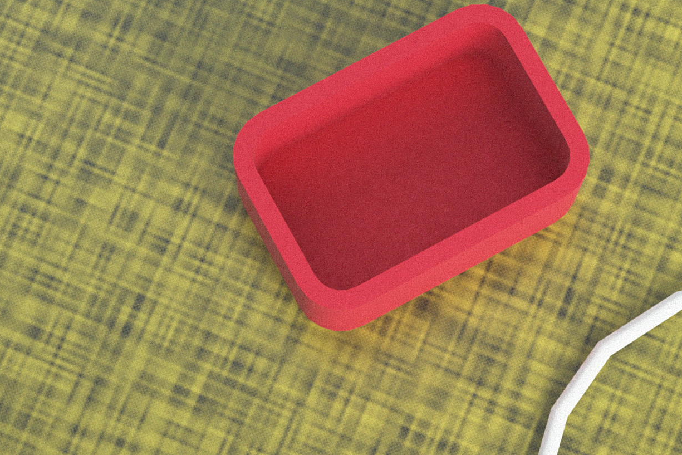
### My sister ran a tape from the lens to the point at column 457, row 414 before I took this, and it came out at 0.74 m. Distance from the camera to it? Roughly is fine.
0.74 m

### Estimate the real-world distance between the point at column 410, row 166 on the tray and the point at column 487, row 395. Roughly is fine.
0.08 m

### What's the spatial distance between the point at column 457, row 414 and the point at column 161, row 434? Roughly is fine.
0.09 m

